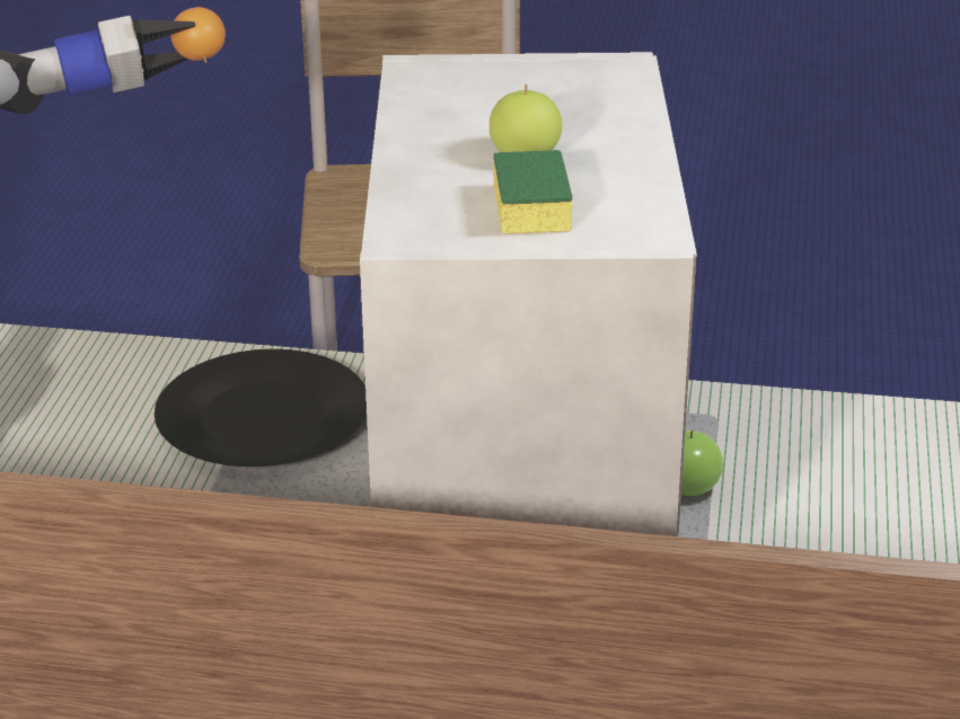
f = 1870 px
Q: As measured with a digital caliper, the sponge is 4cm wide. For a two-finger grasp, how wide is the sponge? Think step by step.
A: Real size = 4.0 cm (given)
No estimate is needed, so the answer is 4.0 cm.
